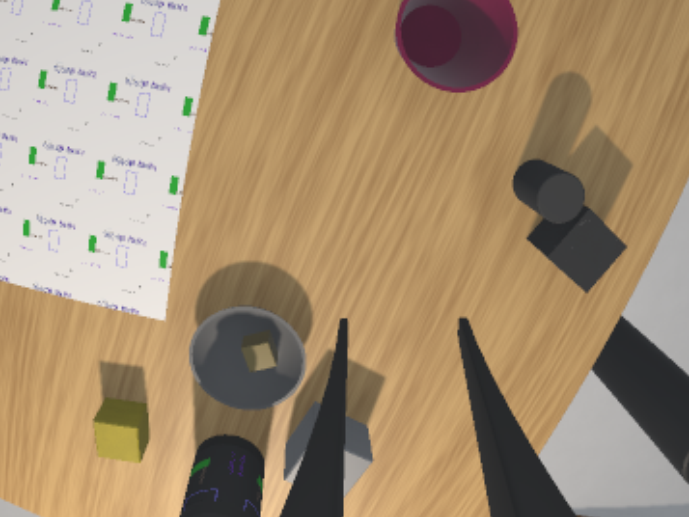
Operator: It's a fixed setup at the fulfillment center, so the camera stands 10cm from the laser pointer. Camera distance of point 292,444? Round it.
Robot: 50cm
